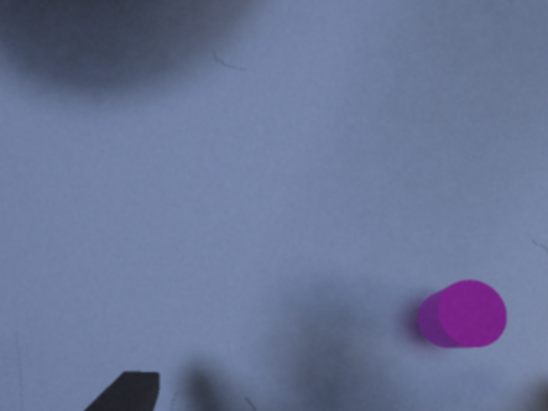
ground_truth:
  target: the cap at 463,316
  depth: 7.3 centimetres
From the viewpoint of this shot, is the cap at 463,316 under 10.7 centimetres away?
Yes

